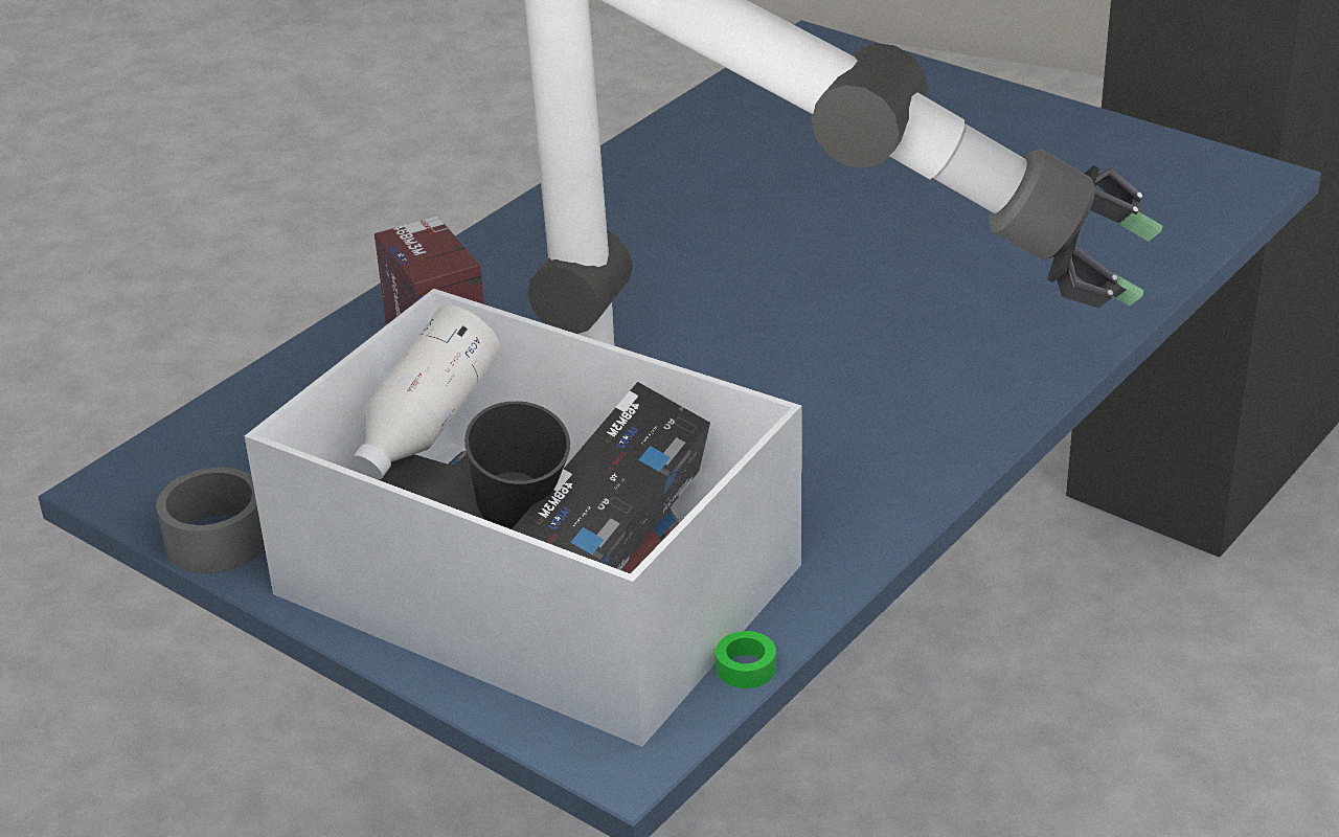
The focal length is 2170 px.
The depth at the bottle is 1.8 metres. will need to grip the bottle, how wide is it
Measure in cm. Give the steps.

Depth ≈ 180.0 cm (from the question)
Opposite edges: (391, 372), (451, 418)
Size in pixels = √((451 - 391)² + (418 - 372)²) = 76 px
Real size = depth × size in pixels / focal length = 180.0 × 76 / 2170 = 6.3 cm
